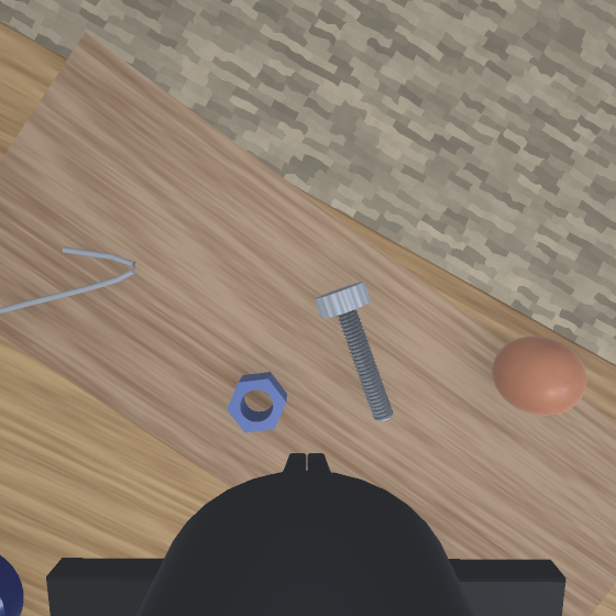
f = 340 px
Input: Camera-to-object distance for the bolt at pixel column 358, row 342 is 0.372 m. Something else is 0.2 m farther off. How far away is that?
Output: 0.572 m
